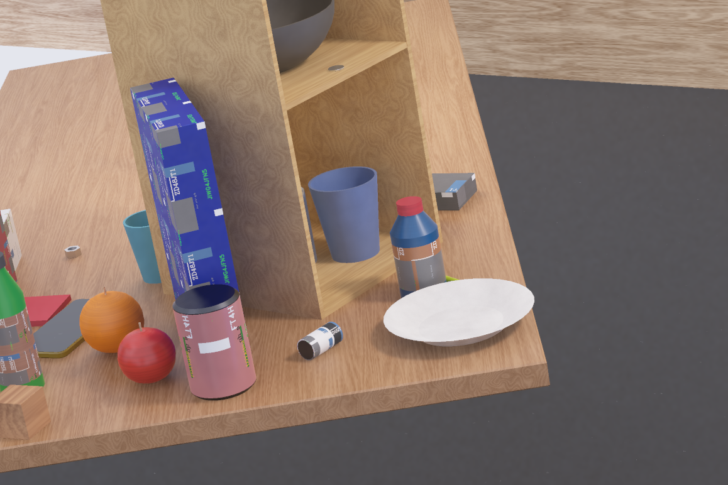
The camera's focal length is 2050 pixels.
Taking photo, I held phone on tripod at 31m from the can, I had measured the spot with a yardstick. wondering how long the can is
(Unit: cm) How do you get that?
31m can't be right, so I'll go by the picture.
Depth ≈ 223.8 cm
Endpoints: (202, 286), (226, 398)
Apparent size = √((226 - 202)² + (398 - 286)²) = 115 px
True size = depth × apparent size / focal length = 223.8 × 115 / 2050 = 12.6 cm
